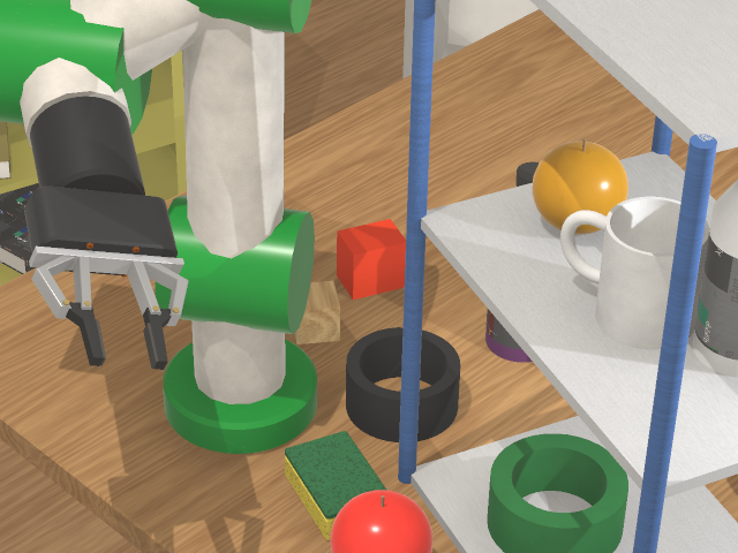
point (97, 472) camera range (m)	1.6
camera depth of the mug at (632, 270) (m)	1.3
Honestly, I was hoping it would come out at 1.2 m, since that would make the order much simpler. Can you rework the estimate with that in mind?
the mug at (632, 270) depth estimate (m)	1.3
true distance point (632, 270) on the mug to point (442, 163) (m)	0.7
